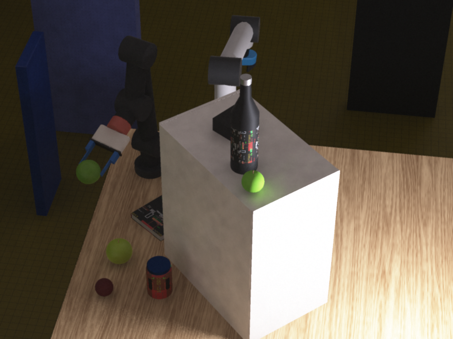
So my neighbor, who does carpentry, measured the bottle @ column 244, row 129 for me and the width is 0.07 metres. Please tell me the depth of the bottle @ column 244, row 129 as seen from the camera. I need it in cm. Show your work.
Actual span = 7.0 cm (from the question)
Edge pixels: (231, 123), (259, 124)
Span in the image = √((259 - 231)² + (124 - 123)²) = 28 px
Focal length ≈ 1100 px
Depth = focal length · actual span / span in the image = 1100 · 7.0 / 28 = 275.0 cm
